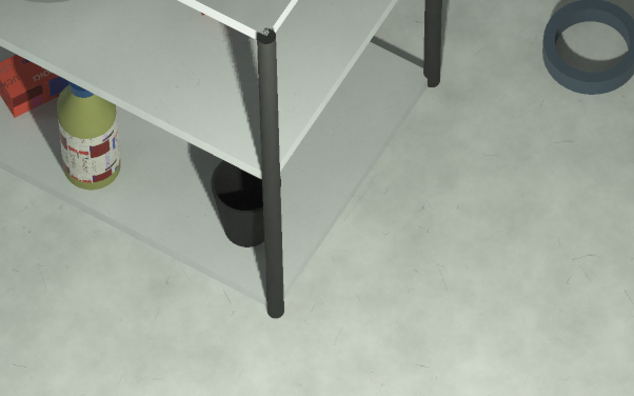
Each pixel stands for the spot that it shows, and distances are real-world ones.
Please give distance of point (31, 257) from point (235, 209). 0.21 meters
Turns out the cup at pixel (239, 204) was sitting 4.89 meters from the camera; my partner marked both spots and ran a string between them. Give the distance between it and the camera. 4.89 meters
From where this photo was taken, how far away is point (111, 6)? 4.72 meters
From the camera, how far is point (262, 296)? 4.85 meters
